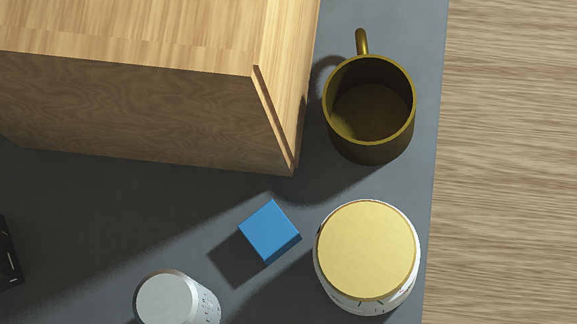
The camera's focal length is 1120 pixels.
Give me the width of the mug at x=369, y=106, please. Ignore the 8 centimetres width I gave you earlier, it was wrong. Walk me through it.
Distance ≈ 99.0 cm
Edges: (328, 78), (413, 128)
Size in pixels = √((413 - 328)² + (128 - 78)²) = 99 px
Real size = distance · size in pixels / focal length = 99.0 · 99 / 1120 = 8.8 cm
